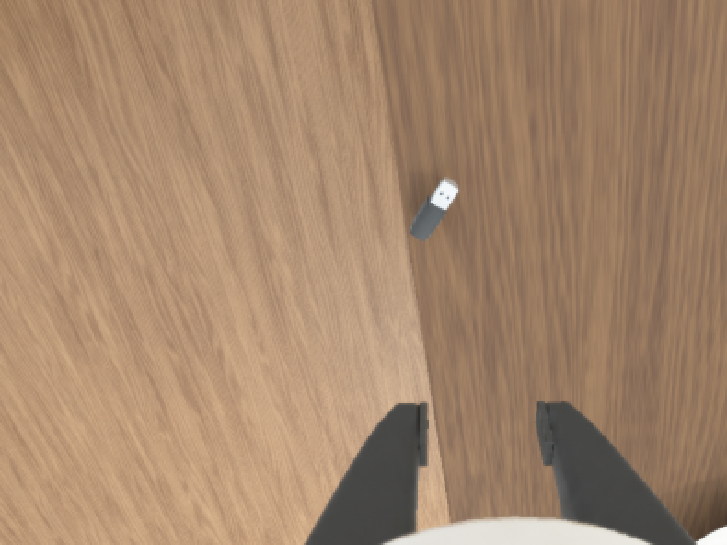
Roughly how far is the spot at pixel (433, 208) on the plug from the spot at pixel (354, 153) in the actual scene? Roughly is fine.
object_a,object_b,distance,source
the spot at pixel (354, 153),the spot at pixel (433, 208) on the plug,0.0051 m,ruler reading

Roughly 0.93 m. The 0.0051 m figure must have the wrong number or unit.

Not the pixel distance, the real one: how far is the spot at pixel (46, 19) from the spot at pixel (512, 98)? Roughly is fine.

1.13 m

